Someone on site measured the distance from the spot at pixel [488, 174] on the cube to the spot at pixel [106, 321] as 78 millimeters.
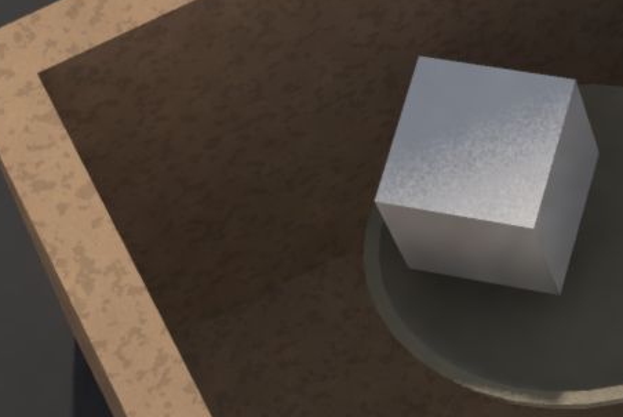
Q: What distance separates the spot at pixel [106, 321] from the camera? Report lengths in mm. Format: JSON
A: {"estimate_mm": 468}
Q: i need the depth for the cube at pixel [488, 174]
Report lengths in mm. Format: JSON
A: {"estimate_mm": 492}
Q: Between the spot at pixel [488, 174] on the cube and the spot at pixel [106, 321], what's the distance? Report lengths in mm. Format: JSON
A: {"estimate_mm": 78}
